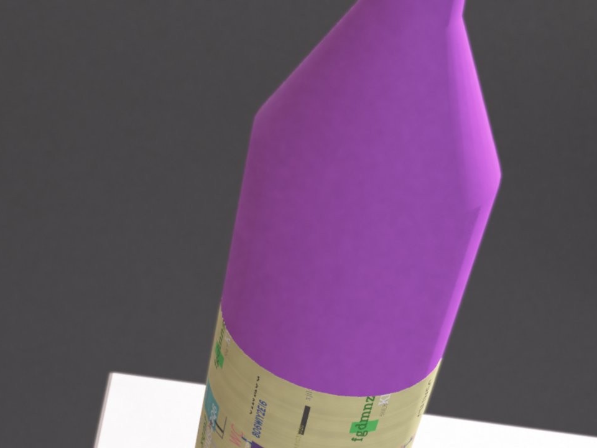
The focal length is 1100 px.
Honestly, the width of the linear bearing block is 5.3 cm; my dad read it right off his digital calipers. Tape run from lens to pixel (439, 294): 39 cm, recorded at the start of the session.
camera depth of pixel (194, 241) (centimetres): 217.6
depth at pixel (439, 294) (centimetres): 39
